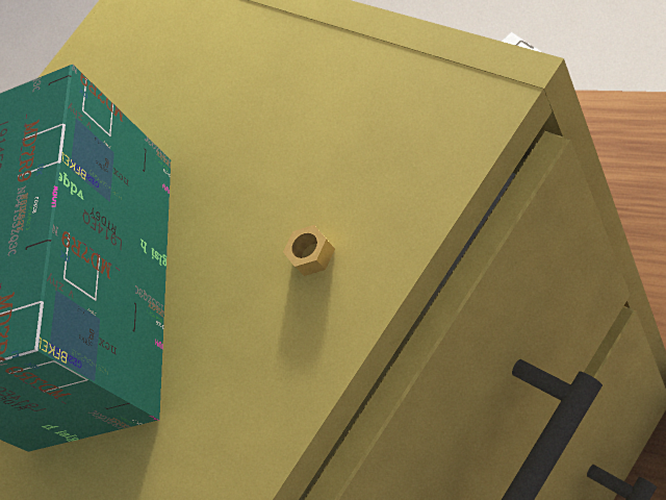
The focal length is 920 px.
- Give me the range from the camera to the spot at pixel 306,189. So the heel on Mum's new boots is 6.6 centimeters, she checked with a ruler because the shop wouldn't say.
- 37.8 centimeters
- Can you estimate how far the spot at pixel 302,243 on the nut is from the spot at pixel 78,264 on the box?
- 8.5 centimeters
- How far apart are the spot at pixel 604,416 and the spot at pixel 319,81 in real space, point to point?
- 24.9 centimeters
